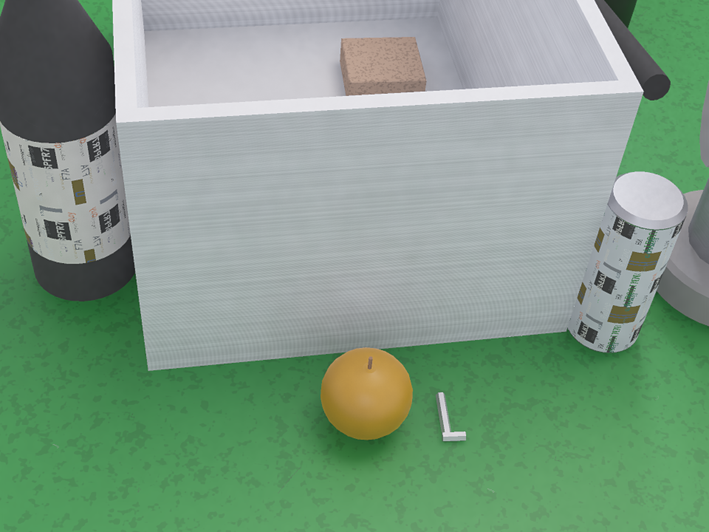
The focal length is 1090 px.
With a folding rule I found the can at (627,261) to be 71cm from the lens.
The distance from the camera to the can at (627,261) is 71cm.
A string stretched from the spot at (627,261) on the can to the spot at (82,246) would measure 36.7cm.
